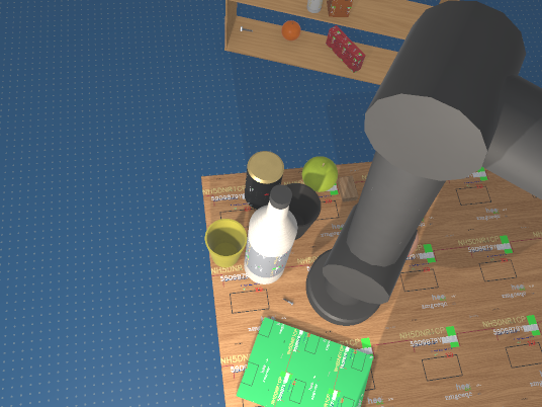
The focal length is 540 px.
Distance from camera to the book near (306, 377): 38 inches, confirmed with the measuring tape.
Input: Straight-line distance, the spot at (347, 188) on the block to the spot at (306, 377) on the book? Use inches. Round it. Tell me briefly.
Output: Straight line: 15 inches.
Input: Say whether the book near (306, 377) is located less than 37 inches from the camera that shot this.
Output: no
